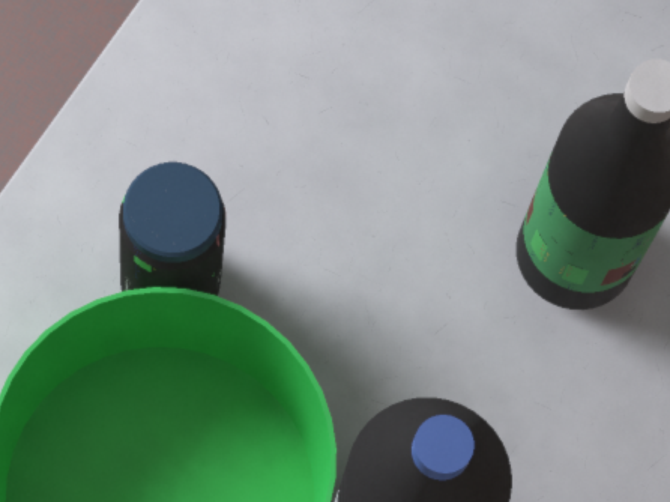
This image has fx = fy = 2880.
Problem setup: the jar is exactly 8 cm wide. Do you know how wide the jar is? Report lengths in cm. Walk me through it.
Physical span = 8.0 cm (given)
So the width is 8.0 cm.
